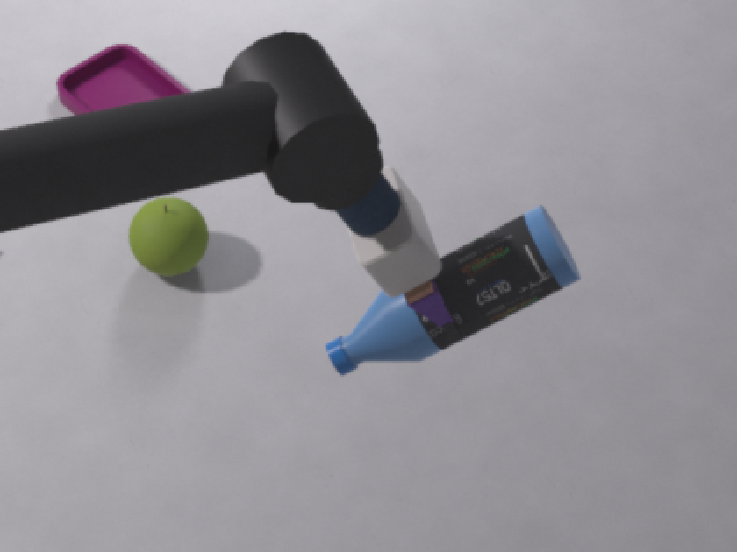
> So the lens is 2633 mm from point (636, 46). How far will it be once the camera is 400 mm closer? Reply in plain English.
Going by the figure you gave, it's 2233 mm.
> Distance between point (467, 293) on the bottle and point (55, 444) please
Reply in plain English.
I get 687 mm.
